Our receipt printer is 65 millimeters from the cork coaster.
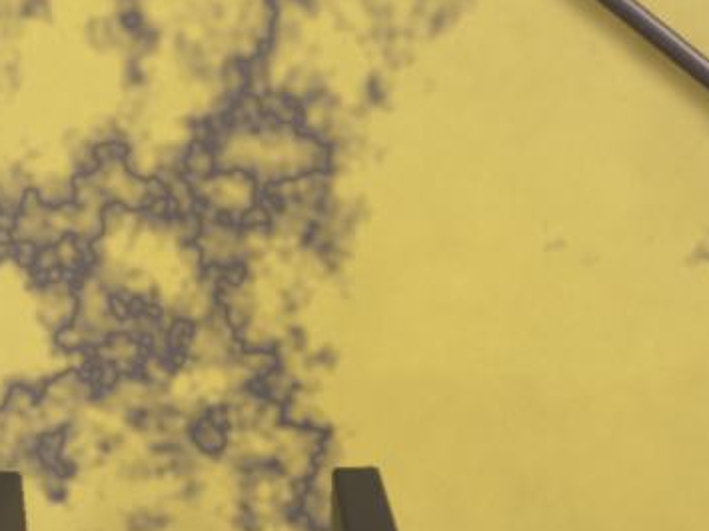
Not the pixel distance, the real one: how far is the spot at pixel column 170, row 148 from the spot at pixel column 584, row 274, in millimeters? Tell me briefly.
roughly 67 millimeters
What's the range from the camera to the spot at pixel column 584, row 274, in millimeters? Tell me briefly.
Close to 135 millimeters.
